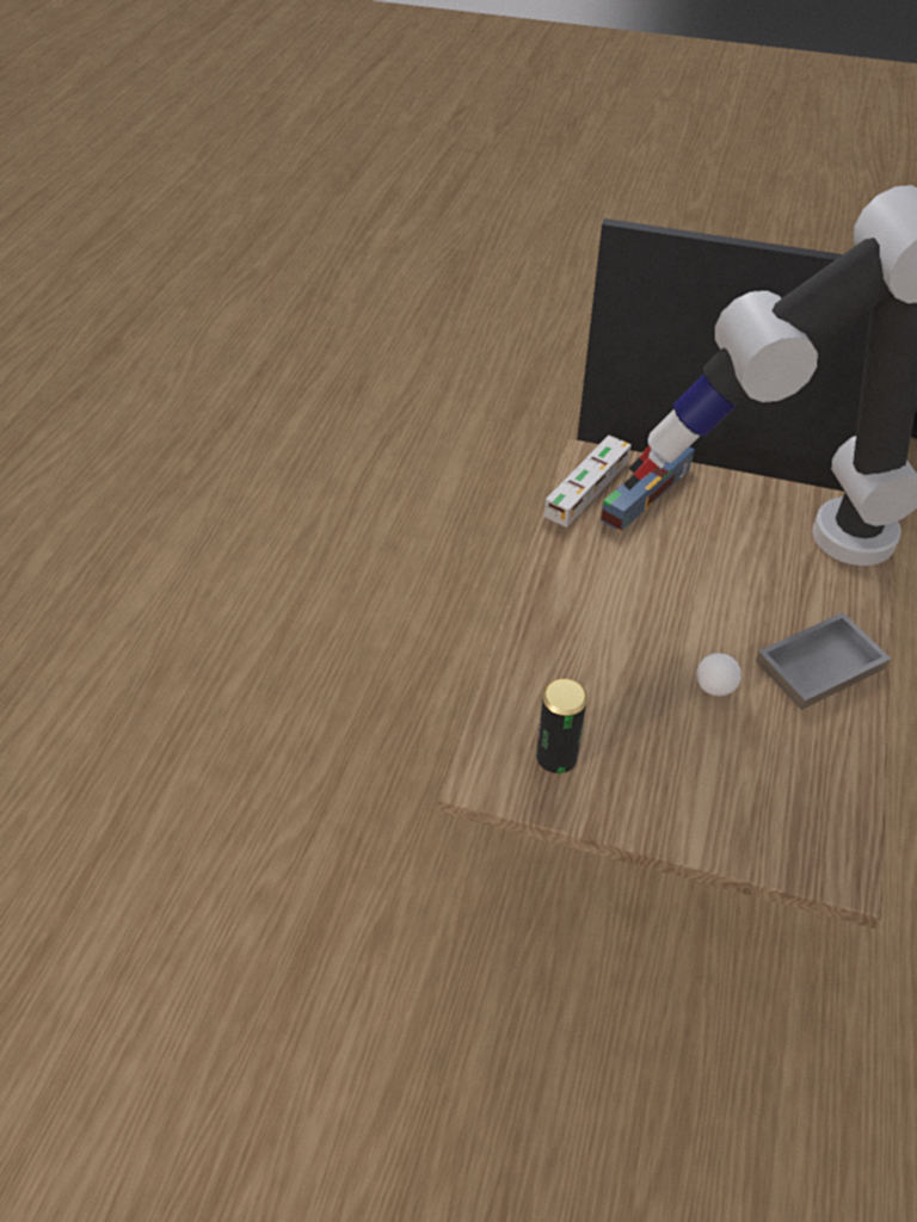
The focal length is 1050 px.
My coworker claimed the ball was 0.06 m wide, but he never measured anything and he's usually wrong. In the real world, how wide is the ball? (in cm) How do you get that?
Depth ≈ 136.6 cm
Endpoints: (697, 674), (739, 674)
Apparent span = 739 - 697 = 42 px
Physical span = depth × apparent span / focal length = 136.6 × 42 / 1050 = 5.5 cm
